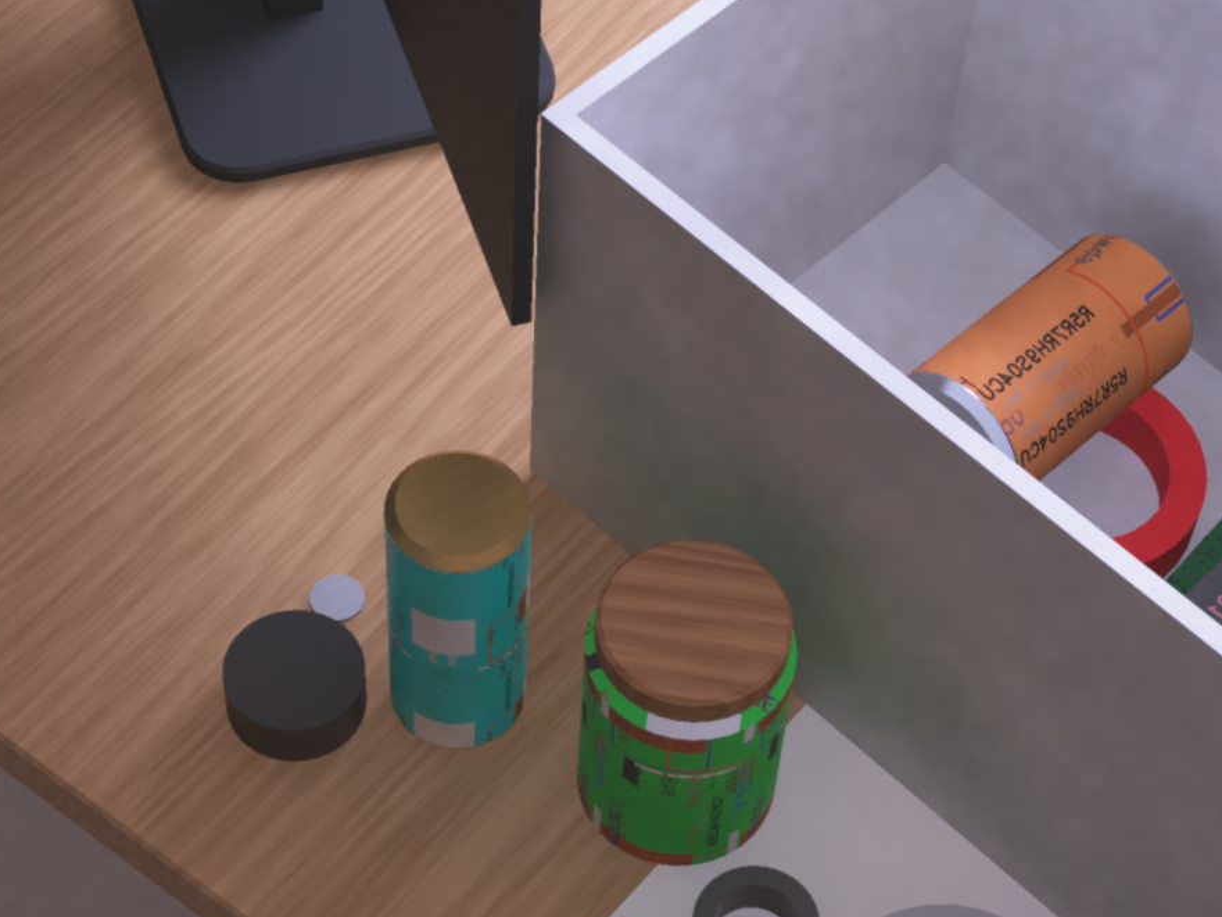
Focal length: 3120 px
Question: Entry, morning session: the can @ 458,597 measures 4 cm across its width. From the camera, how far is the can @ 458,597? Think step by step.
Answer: True size = 4.0 cm, as given
Edge pixels: (387, 599), (527, 599)
Size in pixels = 527 − 387 = 140 px
Distance from the camera = focal length × true size / size in pixels = 3120 × 4.0 / 140 = 89.1 cm
